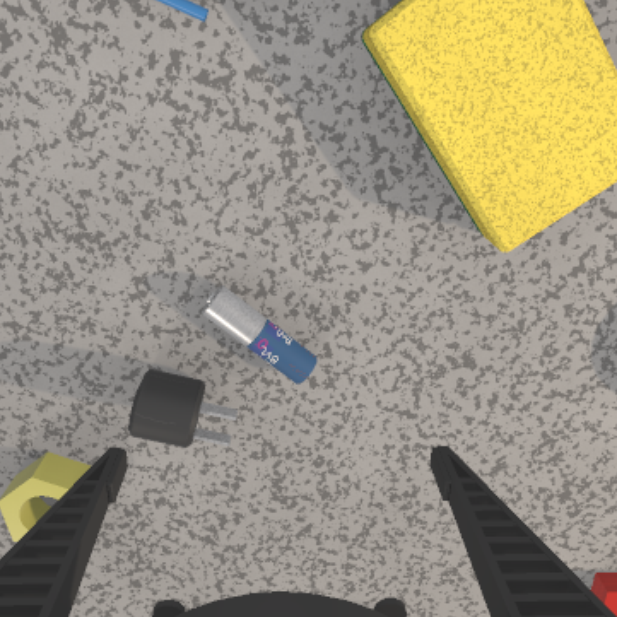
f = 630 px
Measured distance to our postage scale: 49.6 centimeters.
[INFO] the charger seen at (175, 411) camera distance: 24 centimeters
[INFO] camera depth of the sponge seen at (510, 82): 20.4 centimeters
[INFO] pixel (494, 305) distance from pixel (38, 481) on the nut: 20.9 centimeters
